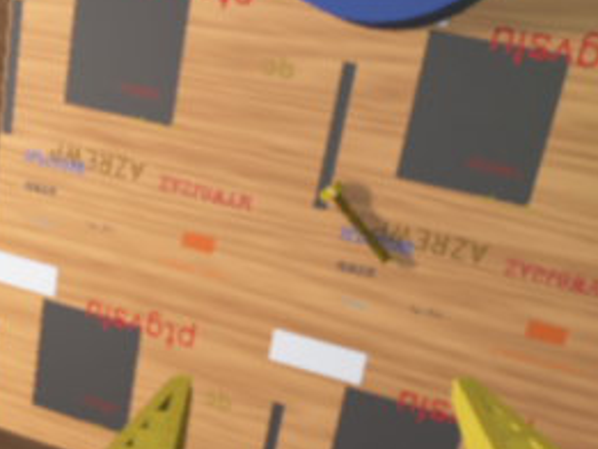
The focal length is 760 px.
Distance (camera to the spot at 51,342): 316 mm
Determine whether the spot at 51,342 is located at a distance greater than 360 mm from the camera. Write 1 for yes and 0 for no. 0
